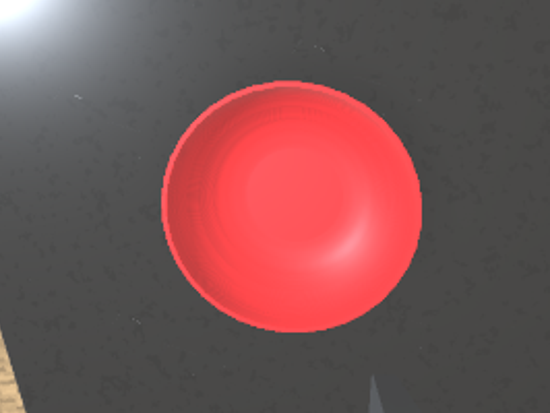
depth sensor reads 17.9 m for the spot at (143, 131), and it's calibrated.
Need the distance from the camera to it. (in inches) Roughly 17.9 inches. The 17.9 m figure must have the wrong number or unit.
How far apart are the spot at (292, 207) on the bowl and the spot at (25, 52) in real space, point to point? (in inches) 8.2 inches.
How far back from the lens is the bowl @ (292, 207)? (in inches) 17.8 inches.
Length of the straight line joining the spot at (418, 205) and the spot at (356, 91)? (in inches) 3.4 inches.
